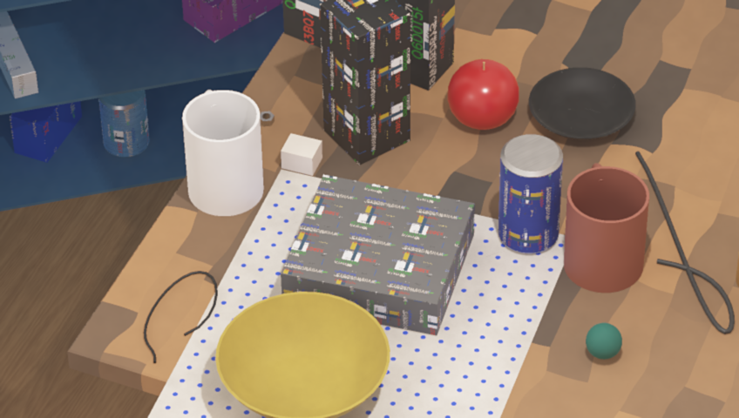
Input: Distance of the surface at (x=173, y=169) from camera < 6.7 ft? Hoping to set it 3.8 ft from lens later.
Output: no
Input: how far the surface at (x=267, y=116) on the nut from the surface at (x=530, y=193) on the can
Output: 1.2 ft
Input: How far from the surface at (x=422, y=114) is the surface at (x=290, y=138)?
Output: 0.5 ft
